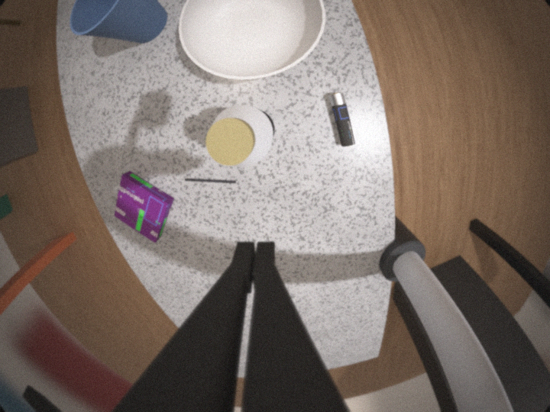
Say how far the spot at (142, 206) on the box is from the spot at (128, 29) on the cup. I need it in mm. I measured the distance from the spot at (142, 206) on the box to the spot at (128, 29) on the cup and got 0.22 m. 220 millimetres.
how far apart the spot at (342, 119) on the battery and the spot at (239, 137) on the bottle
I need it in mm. 141 millimetres.
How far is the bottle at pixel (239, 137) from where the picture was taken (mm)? 111 millimetres.
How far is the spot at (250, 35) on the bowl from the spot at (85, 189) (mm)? 1251 millimetres.
